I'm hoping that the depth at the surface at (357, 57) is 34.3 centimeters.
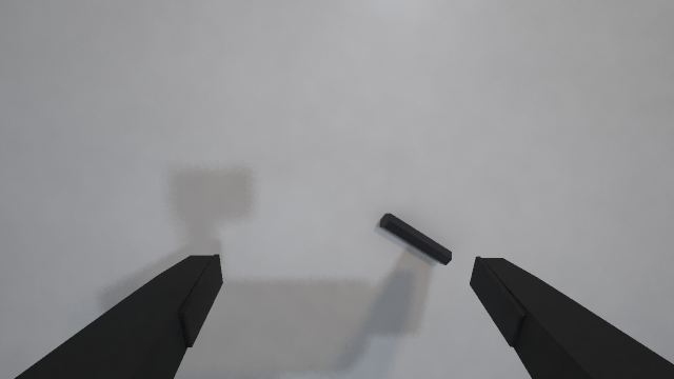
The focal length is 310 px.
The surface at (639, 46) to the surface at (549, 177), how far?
6.9 centimeters
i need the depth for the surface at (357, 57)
13.6 centimeters
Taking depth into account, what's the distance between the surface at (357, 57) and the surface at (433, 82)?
3.7 centimeters
